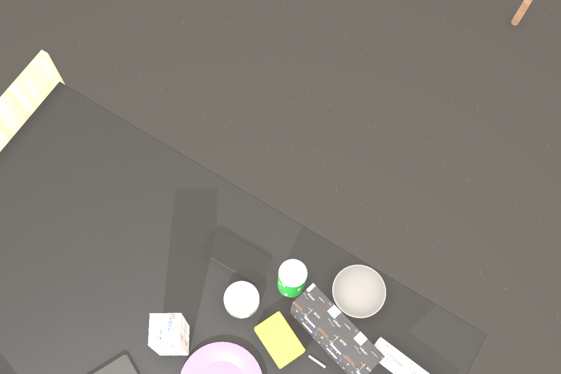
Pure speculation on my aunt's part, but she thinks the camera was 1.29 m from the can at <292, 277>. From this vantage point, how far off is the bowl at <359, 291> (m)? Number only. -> 1.63
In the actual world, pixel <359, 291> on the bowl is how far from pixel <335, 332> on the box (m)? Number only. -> 0.2
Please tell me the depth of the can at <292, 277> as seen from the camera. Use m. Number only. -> 1.52
